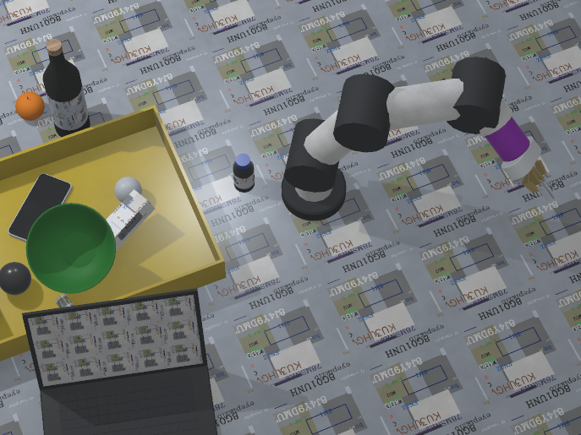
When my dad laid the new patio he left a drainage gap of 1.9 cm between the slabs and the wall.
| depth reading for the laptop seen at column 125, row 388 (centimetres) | 314 |
